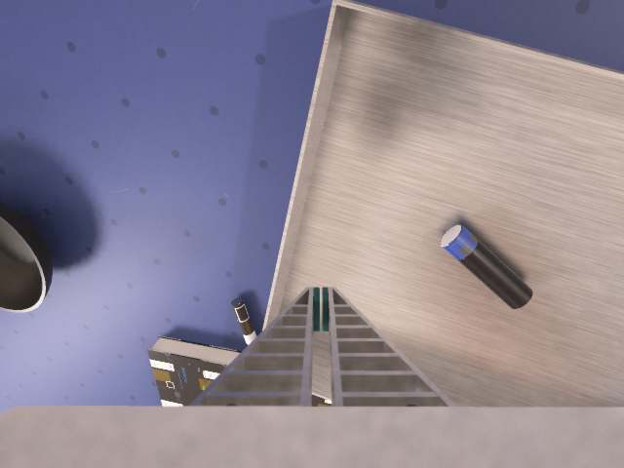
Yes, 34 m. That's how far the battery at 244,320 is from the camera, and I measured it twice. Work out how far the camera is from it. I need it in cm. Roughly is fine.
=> I think there's been a mix-up: it looks like 34 centimetres, not 34 m.
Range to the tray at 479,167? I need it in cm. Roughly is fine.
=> 24 centimetres
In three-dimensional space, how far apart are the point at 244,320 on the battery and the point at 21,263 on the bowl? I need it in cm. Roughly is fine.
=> 23 centimetres
